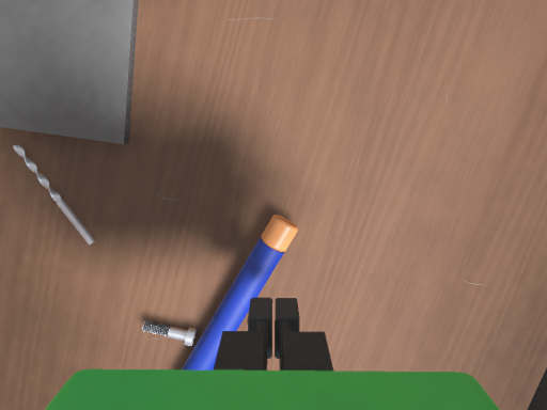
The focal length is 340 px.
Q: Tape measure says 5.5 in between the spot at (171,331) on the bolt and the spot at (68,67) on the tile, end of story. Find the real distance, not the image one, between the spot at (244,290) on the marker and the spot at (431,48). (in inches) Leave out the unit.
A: 6
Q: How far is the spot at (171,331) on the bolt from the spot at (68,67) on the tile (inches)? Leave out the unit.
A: 5.5
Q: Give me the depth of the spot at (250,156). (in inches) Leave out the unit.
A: 6.9
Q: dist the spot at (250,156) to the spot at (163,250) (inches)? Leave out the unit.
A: 2.7
